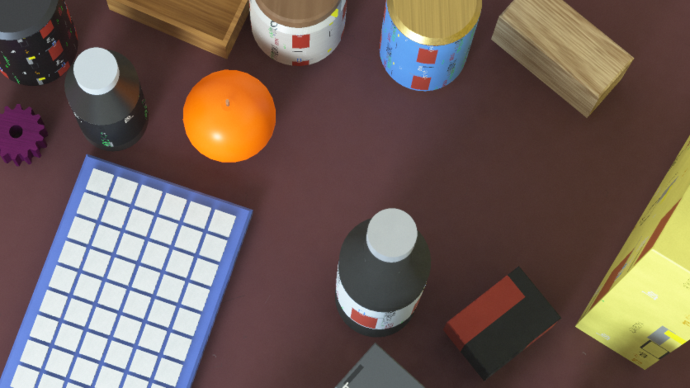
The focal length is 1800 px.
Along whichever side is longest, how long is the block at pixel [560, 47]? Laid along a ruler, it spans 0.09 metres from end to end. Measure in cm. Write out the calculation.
Actual size ≈ 9.0 cm (given)
So the length is 9.0 cm.
